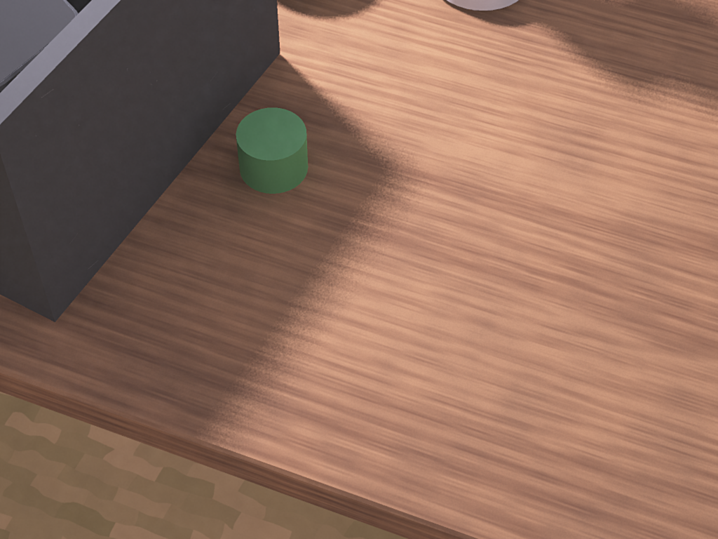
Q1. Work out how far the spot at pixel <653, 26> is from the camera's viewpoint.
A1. I'd say 37 in.

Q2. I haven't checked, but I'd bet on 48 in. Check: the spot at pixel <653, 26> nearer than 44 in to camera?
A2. Yes.

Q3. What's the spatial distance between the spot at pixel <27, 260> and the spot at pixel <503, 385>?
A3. 11 in or so.

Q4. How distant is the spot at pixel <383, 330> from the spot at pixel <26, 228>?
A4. Roughly 9 in in a straight line.

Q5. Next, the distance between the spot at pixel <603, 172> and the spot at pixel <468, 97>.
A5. Roughly 4 in.

